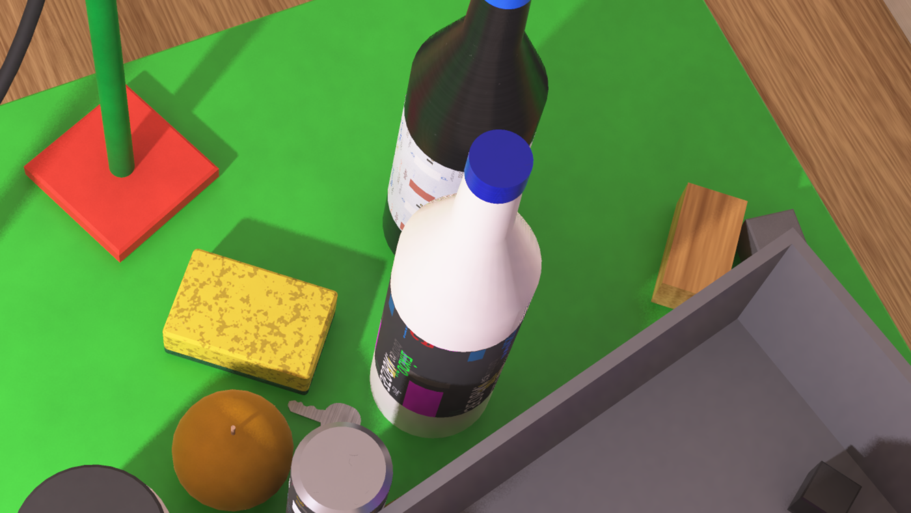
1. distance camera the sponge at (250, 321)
Around 1.028 metres.
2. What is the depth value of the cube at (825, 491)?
It's about 1.027 metres away.
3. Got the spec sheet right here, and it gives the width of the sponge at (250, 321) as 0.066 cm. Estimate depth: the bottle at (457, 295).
Somewhere near 0.863 metres.
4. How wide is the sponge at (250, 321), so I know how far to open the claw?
Roughly 0.066 metres. The 0.066 cm figure must have the wrong number or unit.
